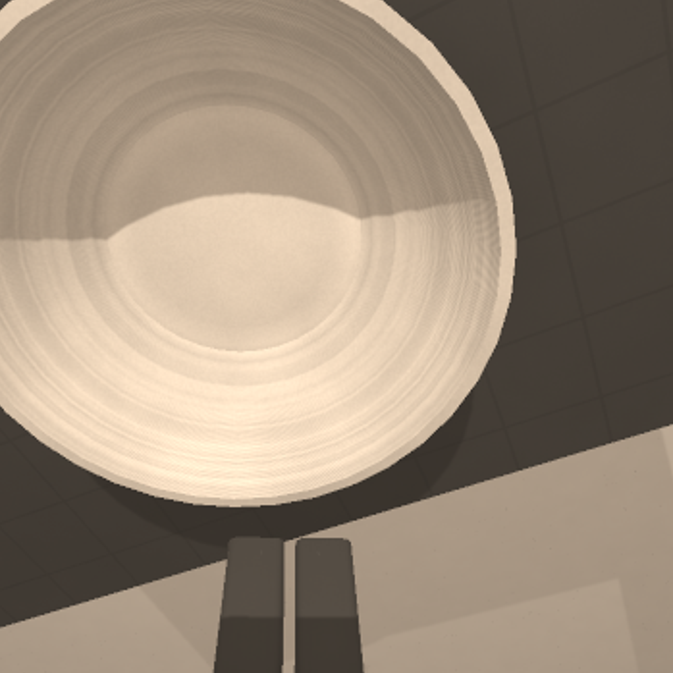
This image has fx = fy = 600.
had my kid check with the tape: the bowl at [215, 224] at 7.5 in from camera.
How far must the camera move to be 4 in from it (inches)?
3.5 in
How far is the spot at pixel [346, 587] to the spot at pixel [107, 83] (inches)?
5.7 in
